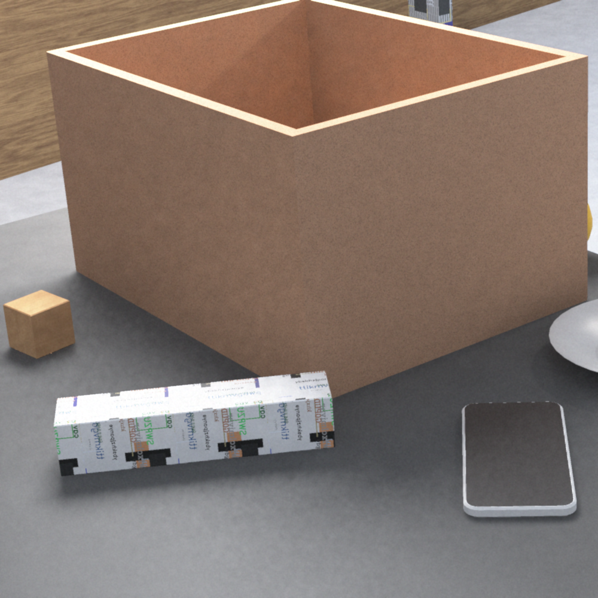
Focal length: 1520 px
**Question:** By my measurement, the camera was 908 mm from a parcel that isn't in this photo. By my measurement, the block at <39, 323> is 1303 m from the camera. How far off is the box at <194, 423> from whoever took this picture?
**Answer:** 1108 mm

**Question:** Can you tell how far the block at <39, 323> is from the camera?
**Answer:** 1303 m can't be right. It looks like about 1303 mm.

